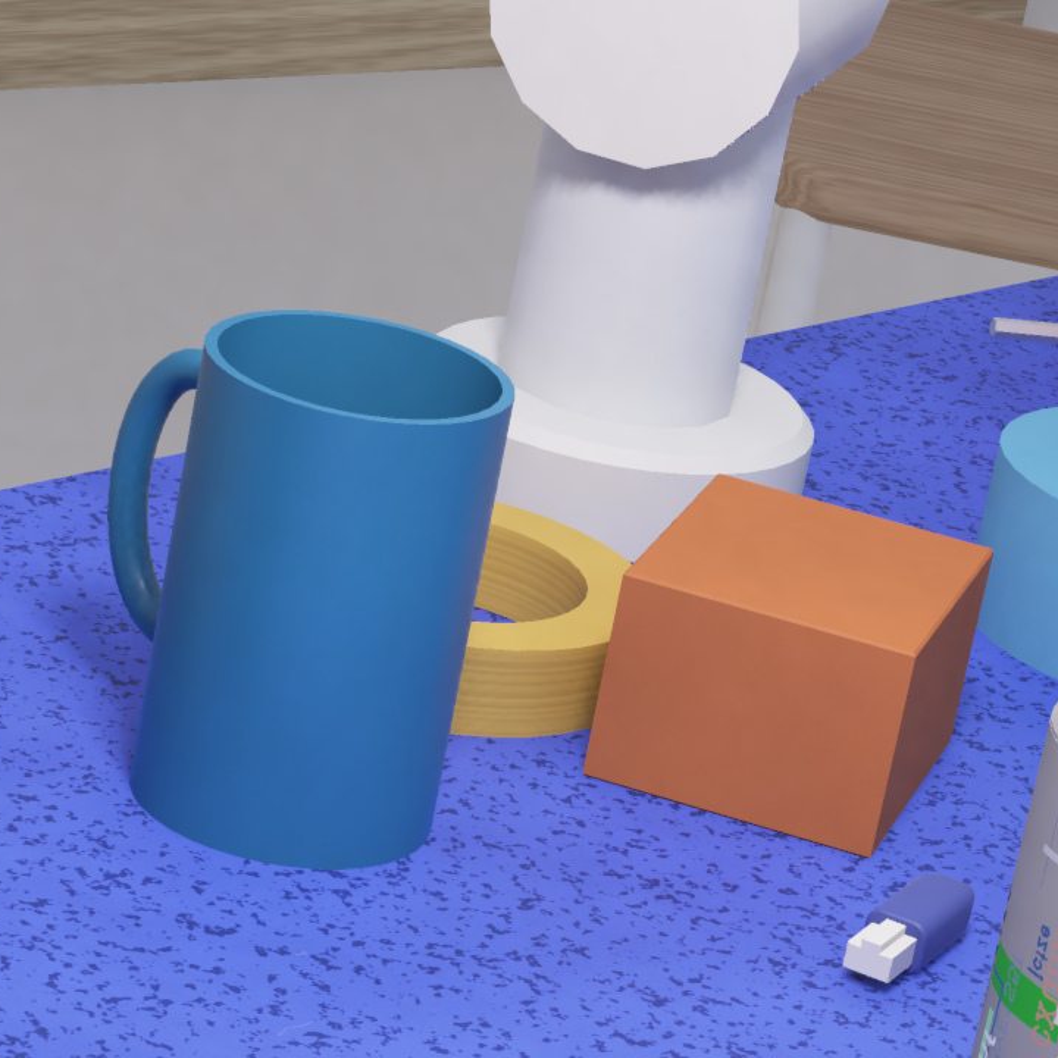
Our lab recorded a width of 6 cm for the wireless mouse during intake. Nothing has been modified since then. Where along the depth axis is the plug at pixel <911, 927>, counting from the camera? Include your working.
Actual span ≈ 1.7 cm
Opposite edges: (886, 901), (932, 958)
Span in the image = √((932 − 886)² + (958 − 901)²) = 73 px
Focal length ≈ 5330 px
Depth = focal length × actual span / span in the image = 5330 × 1.7 / 73 = 124.1 cm
